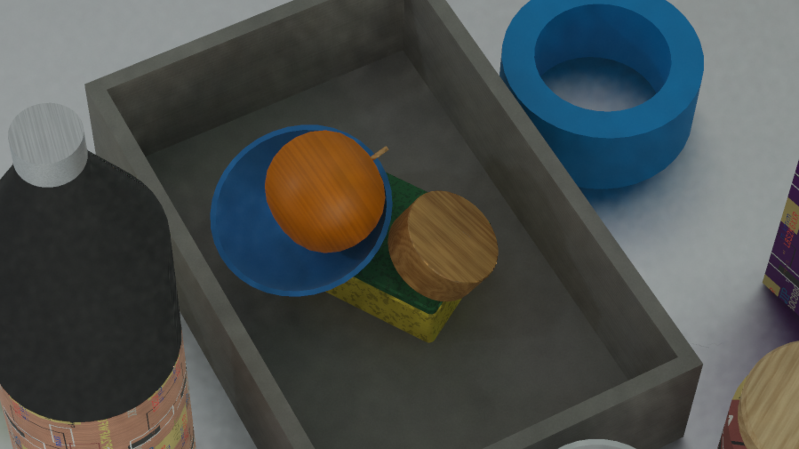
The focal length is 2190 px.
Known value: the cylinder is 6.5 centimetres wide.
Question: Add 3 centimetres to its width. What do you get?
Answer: Going by the figure you gave, it's 9.5 centimetres.

